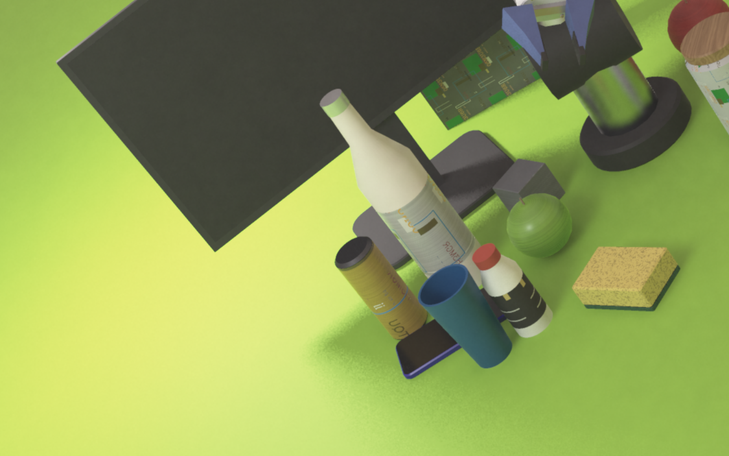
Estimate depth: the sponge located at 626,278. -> 2.06 m
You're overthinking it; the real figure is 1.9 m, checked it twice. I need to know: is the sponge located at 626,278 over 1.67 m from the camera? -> Yes
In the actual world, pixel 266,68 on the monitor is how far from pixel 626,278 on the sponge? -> 0.52 m
